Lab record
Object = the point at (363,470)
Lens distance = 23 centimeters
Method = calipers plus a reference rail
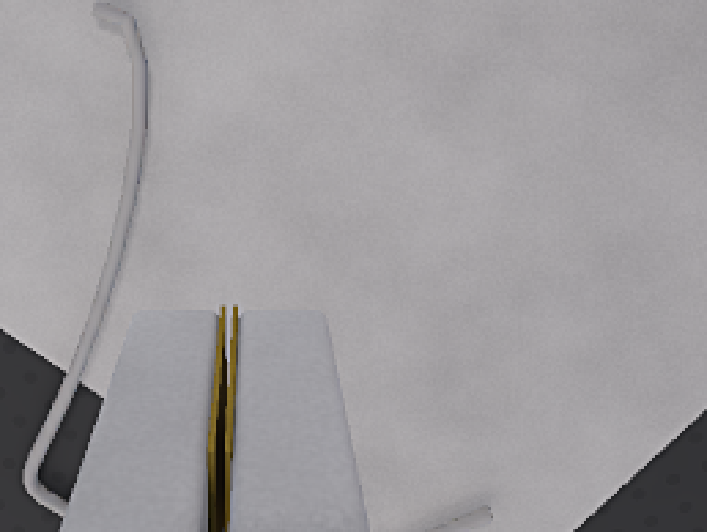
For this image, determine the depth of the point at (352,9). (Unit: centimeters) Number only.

17.6

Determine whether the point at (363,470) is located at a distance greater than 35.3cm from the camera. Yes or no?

no

